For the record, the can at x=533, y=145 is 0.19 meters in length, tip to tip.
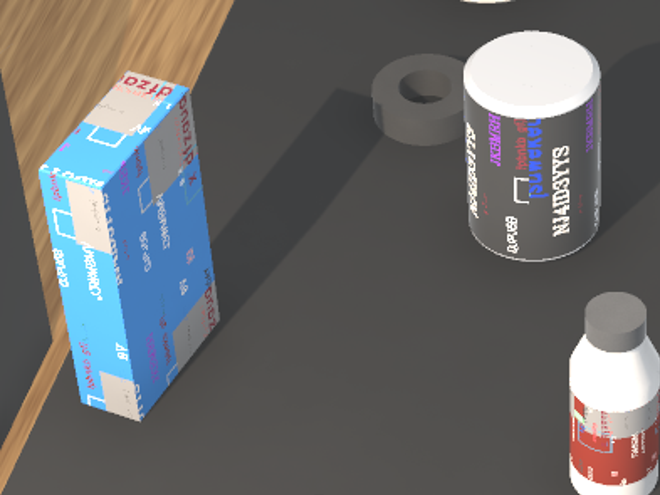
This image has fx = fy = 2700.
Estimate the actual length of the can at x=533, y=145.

0.19 meters.

